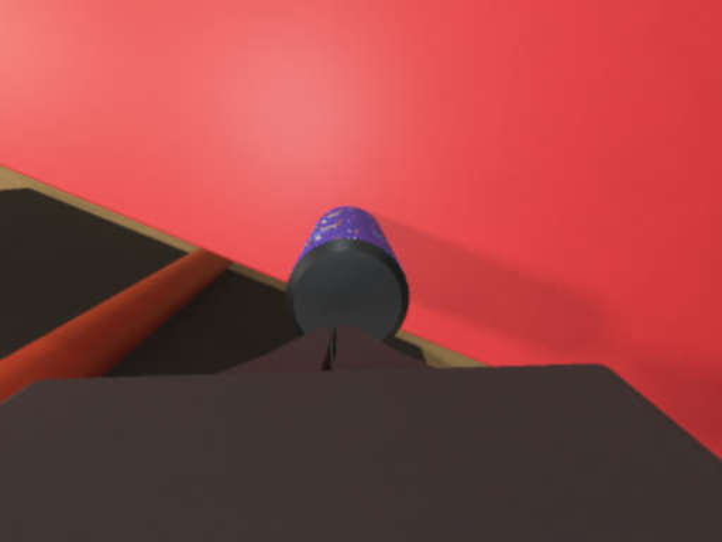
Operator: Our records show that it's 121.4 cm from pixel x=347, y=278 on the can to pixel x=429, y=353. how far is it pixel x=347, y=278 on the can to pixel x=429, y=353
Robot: 121.4 cm
